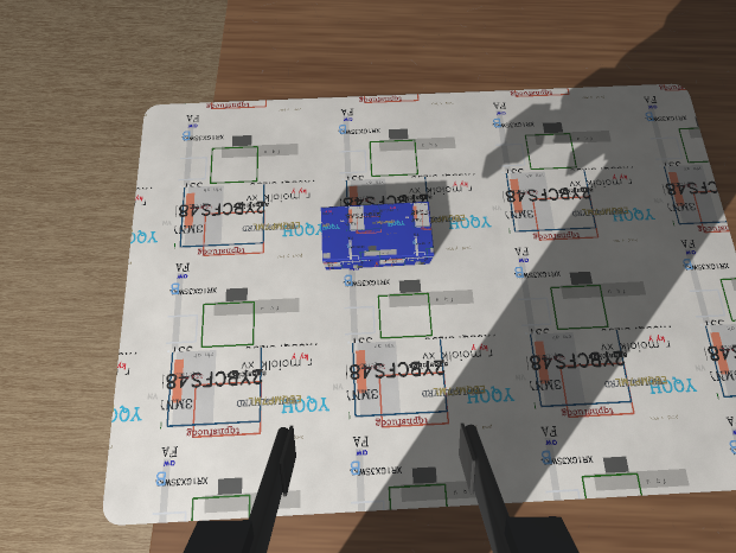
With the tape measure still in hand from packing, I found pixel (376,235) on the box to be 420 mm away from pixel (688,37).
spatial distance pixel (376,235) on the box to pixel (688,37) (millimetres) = 420
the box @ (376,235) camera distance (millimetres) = 336
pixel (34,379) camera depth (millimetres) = 1255
